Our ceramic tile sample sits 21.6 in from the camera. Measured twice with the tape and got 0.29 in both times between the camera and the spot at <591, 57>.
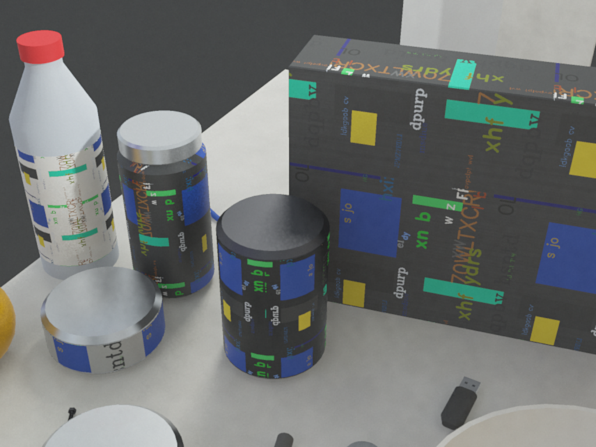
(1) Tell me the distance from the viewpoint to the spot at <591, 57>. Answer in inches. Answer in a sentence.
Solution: That 0.29 in doesn't fit this picture. I'd estimate 68.3 in.
